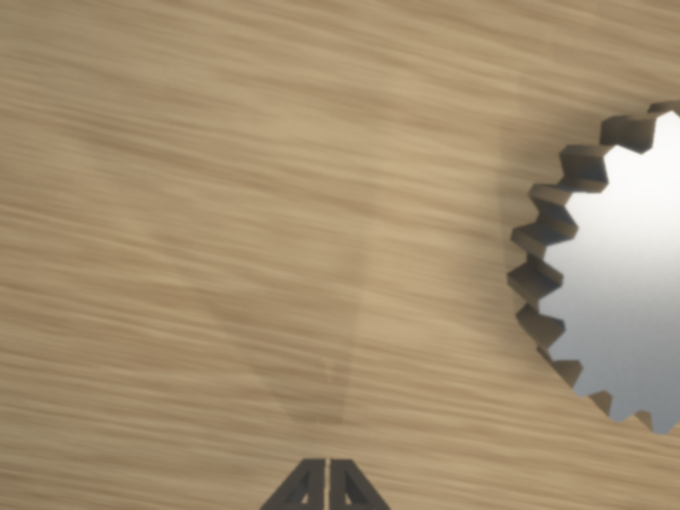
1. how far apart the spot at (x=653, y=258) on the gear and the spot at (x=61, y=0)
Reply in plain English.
Roughly 3.8in in a straight line.
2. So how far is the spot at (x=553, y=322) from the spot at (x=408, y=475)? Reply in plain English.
1.7in
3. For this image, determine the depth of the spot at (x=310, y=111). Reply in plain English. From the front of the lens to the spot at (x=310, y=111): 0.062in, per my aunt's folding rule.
0.062in can't be right. It looks like about 3in.
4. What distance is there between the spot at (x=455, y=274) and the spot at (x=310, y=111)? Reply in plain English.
That's roughly 1.5in.
